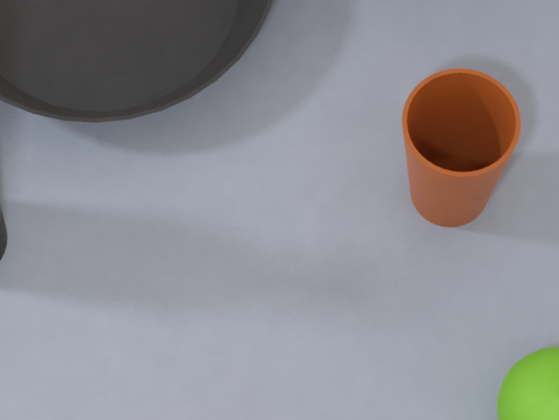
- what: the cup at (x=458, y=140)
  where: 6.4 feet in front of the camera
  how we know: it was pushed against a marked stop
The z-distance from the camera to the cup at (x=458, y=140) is 6.4 feet.
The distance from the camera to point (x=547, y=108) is 6.6 feet.
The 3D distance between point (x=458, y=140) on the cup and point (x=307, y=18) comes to 0.6 feet.
